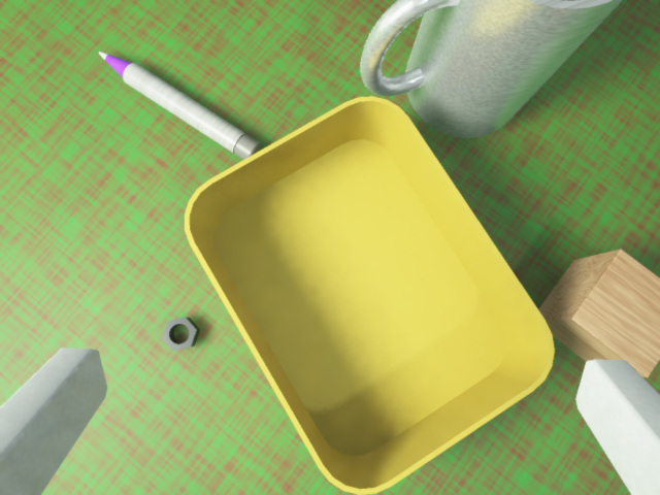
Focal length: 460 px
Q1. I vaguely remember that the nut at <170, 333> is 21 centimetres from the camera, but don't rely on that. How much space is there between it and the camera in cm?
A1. 24.7 cm.

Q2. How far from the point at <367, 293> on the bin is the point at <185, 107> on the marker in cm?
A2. 14.5 cm.

